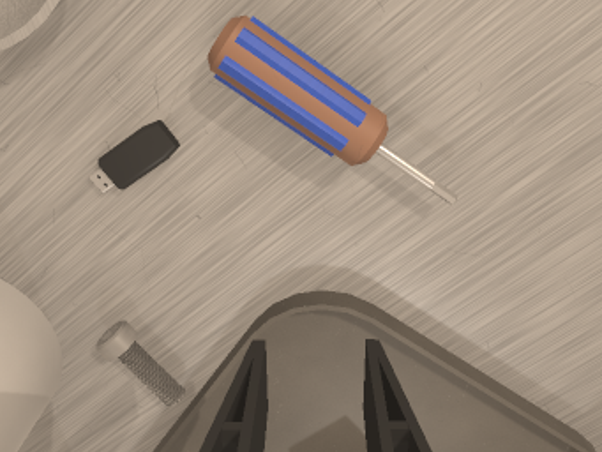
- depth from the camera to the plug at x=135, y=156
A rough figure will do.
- The camera sees the plug at x=135, y=156 at a depth of 8 inches.
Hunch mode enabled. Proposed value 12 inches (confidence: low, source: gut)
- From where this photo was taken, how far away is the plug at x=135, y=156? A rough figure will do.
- The depth of the plug at x=135, y=156 is 8 inches.
